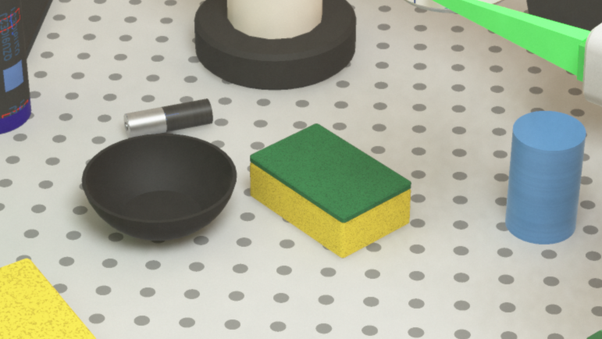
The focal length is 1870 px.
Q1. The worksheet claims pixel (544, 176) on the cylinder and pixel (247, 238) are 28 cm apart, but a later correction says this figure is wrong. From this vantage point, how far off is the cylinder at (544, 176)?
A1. About 136 cm

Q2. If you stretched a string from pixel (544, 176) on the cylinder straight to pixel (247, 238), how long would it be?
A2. About 22 cm

